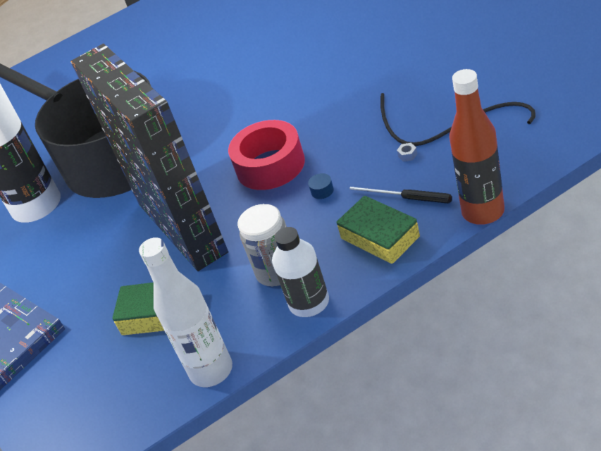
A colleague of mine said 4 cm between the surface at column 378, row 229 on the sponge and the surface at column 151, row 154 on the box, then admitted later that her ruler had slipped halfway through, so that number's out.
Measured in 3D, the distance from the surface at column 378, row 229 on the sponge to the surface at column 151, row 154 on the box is 33 cm.
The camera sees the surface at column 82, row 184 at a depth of 154 cm.
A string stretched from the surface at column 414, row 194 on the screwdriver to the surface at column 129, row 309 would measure 43 cm.
